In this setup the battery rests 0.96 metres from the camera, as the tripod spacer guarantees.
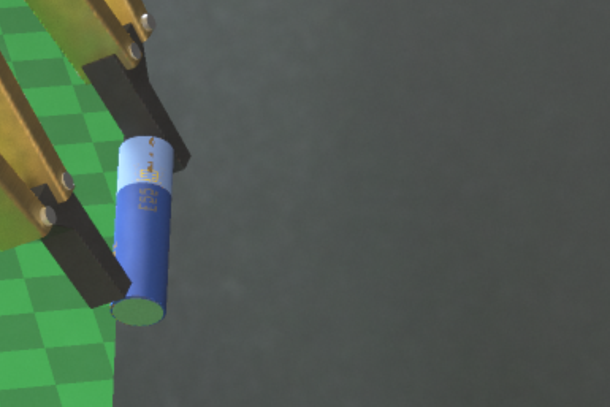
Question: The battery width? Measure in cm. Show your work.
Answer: Distance ≈ 96.0 cm (as stated)
Endpoints: (114, 229), (168, 232)
Span in the image = √((168 - 114)² + (232 - 229)²) = 54 px
Focal length ≈ 3040 px
Real span = distance · span in the image / focal length = 96.0 · 54 / 3040 = 1.7 cm
